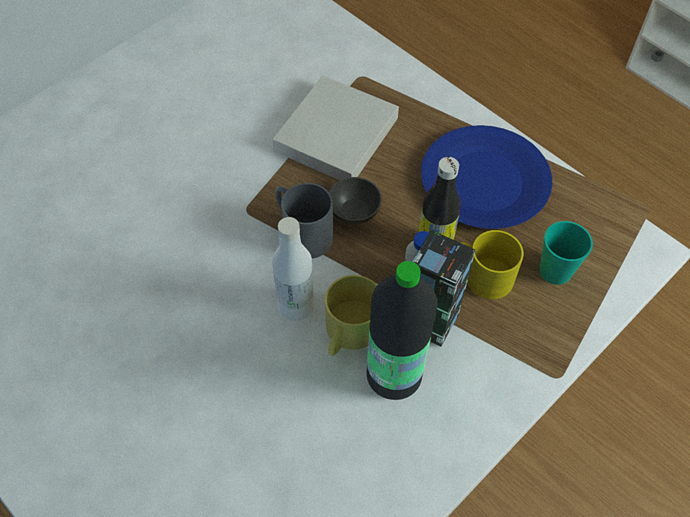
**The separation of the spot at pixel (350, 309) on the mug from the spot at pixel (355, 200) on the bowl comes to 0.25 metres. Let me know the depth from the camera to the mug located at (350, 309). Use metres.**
1.5

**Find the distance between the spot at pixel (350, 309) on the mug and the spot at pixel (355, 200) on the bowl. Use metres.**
0.25

